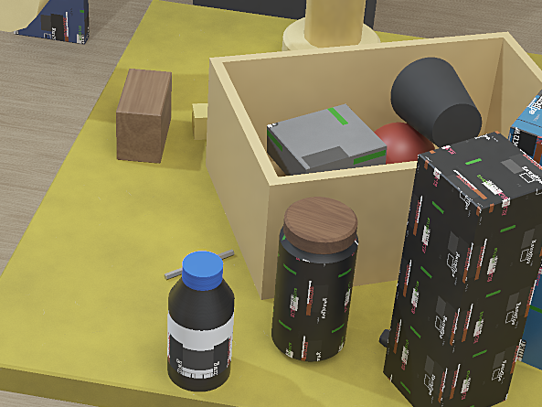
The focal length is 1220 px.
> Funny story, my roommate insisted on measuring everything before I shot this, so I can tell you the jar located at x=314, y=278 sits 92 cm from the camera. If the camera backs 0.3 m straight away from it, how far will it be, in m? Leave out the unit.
1.22
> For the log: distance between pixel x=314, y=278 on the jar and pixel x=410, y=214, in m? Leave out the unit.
0.094
